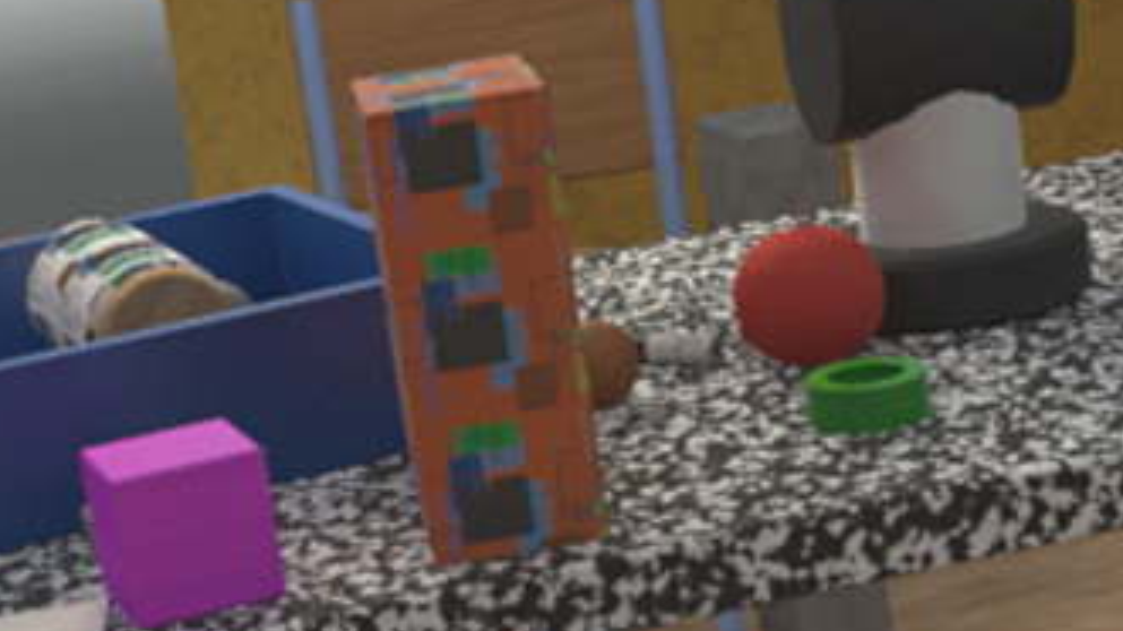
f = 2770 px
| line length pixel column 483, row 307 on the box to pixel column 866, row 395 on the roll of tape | 18.7 cm |
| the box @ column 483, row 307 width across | 6.7 cm |
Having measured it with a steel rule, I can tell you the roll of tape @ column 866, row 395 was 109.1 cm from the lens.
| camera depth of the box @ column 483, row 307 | 99 cm |
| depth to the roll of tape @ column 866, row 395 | 109.1 cm |
